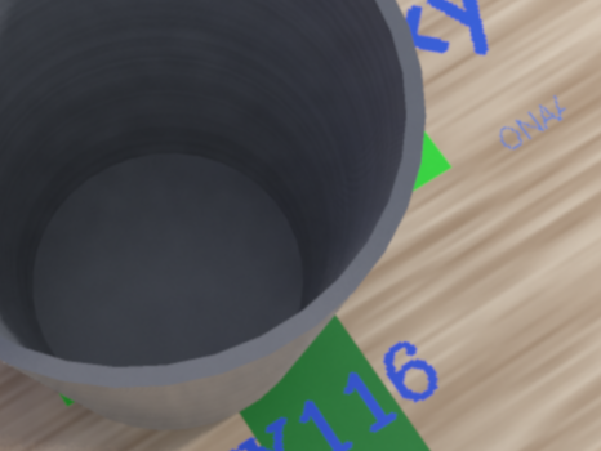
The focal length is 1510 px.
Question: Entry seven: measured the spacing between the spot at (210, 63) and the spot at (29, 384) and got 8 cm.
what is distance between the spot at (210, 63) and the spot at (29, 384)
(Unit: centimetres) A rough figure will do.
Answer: 8

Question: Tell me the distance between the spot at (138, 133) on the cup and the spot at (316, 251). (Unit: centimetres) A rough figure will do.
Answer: 5

